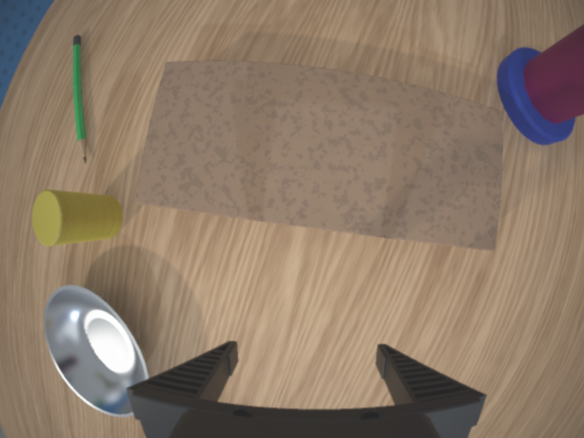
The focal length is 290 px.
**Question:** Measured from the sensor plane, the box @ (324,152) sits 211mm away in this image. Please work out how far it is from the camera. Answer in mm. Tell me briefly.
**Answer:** The camera is separated from the box @ (324,152) by 211 mm.

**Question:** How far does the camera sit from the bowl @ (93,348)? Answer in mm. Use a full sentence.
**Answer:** Seen from the camera, the bowl @ (93,348) lies at a depth of 273 mm.

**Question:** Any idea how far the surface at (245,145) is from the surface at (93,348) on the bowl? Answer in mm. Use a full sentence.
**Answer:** The vector from the surface at (93,348) on the bowl to the surface at (245,145) has a length of 309 mm.

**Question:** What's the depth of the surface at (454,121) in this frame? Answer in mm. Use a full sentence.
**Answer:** The distance from the camera to the surface at (454,121) is 204 mm.

